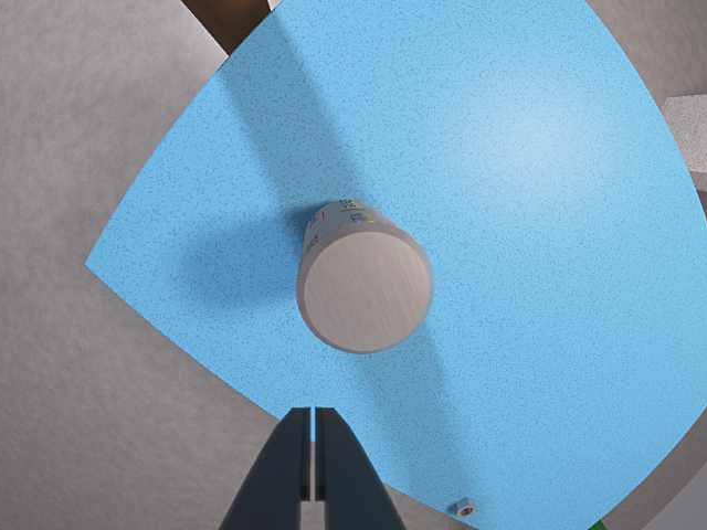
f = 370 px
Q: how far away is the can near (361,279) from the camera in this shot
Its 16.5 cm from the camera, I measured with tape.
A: 16.5 cm
